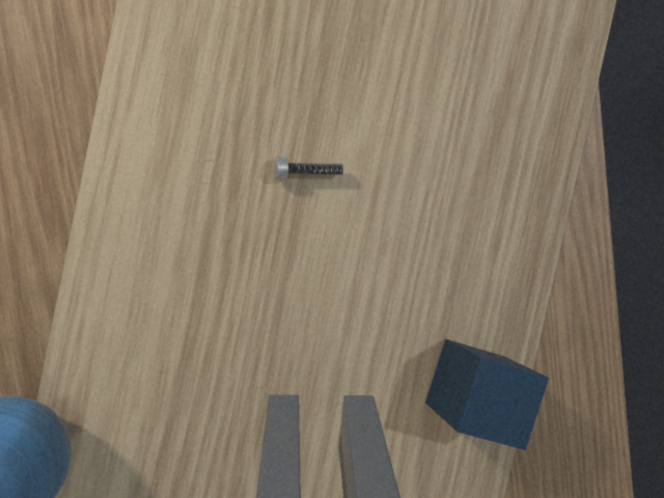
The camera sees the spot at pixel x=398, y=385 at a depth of 0.34 metres.
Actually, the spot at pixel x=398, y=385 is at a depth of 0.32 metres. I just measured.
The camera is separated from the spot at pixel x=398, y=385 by 0.32 metres.
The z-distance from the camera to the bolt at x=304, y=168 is 0.29 metres.
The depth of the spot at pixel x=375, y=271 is 0.31 metres.
